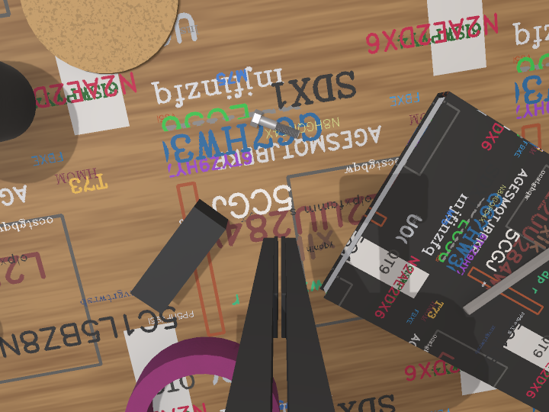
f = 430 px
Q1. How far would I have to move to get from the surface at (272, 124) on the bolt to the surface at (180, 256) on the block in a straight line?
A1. approx. 3.9 inches

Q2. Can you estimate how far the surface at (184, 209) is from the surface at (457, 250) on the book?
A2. approx. 7.1 inches

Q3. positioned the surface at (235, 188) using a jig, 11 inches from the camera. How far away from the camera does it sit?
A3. 11 inches

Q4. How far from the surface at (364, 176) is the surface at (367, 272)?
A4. approx. 2.5 inches

